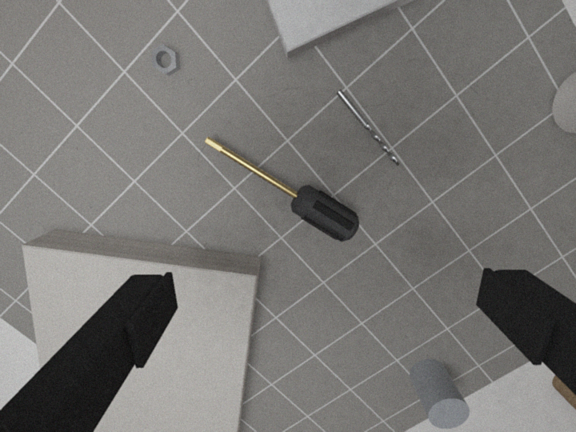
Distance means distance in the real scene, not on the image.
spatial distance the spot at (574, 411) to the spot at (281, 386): 24.1 centimeters
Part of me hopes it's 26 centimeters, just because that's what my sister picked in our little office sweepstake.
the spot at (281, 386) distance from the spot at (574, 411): 24.1 centimeters
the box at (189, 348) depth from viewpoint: 19.7 centimeters
